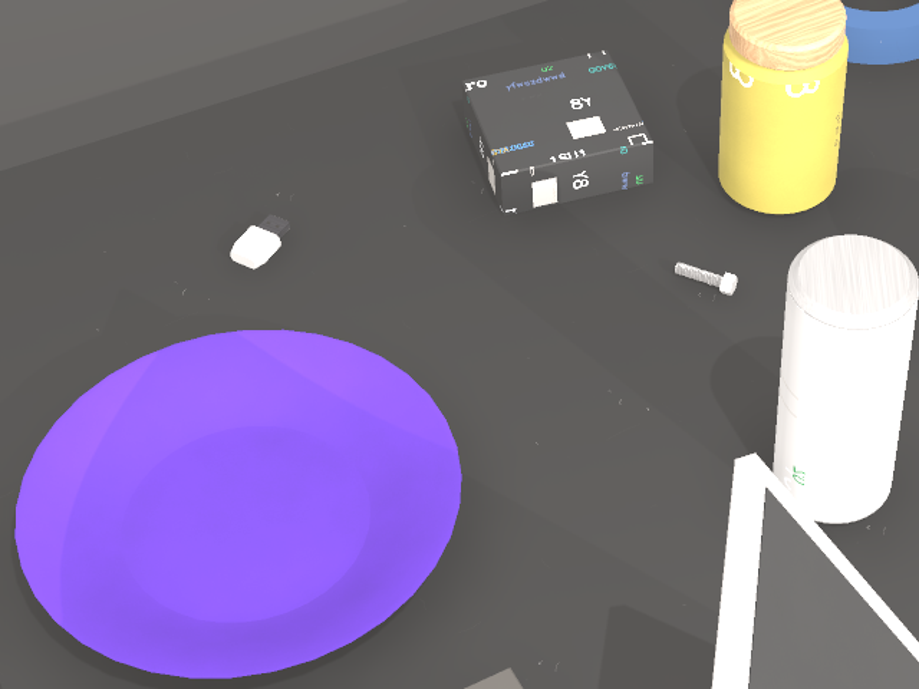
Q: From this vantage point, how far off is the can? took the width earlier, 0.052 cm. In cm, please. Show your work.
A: 0.052 cm can't be right, so I'll go by the picture.
Physical size ≈ 5.2 cm
Edges: (780, 374), (904, 384)
Size in the image = √((904 - 780)² + (384 - 374)²) = 124 px
Focal length ≈ 2100 px
Distance = focal length × physical size / size in the image = 2100 × 5.2 / 124 = 88.1 cm
